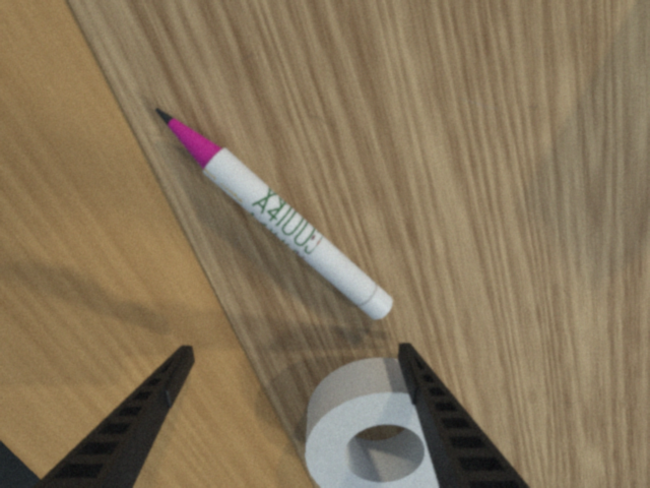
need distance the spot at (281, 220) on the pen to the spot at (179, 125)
4.2 cm.
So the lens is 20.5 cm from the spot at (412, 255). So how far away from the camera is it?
20.5 cm.
